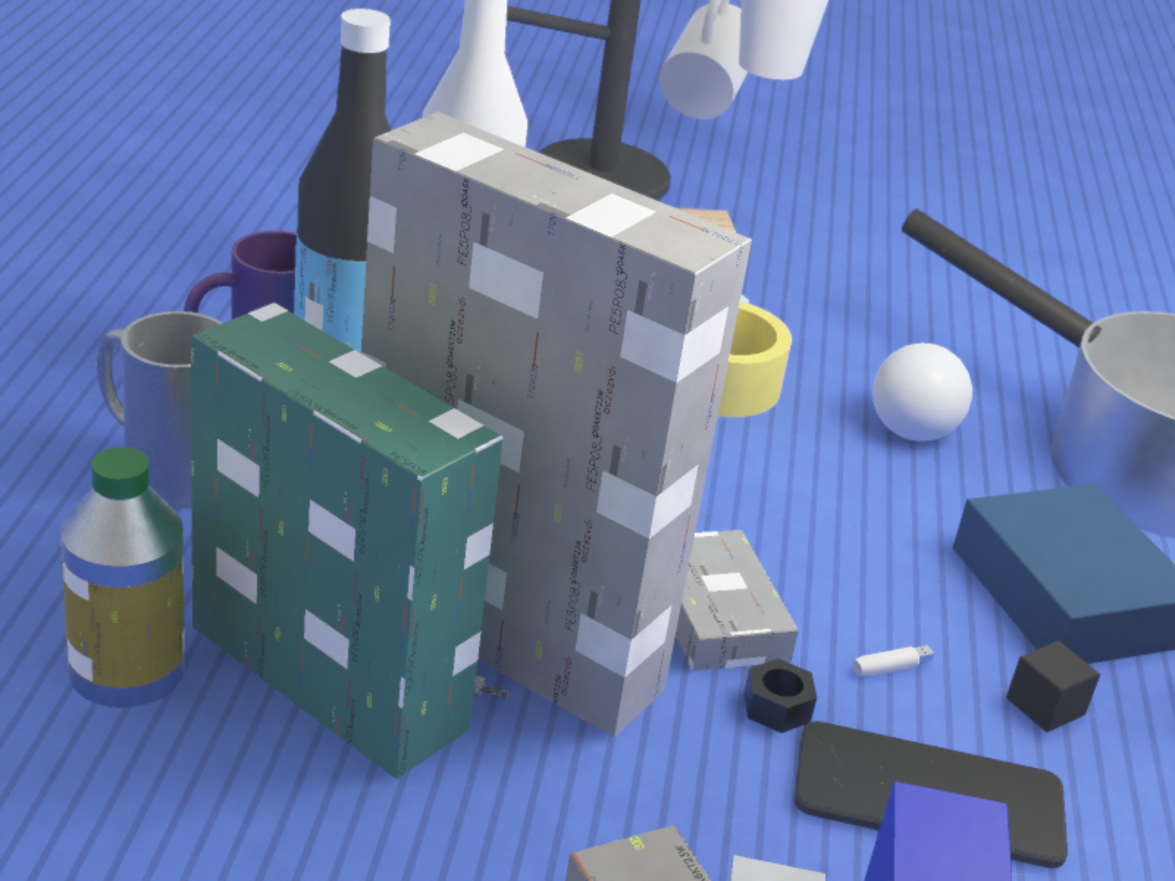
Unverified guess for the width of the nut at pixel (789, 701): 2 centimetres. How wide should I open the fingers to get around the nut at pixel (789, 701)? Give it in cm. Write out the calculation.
Distance ≈ 102.2 cm
Endpoints: (744, 686), (814, 704)
Size in the image = √((814 − 744)² + (704 − 686)²) = 72 px
Focal length ≈ 1730 px
Actual size = distance × size in the image ÷ focal length = 102.2 × 72 ÷ 1730 = 4.3 cm
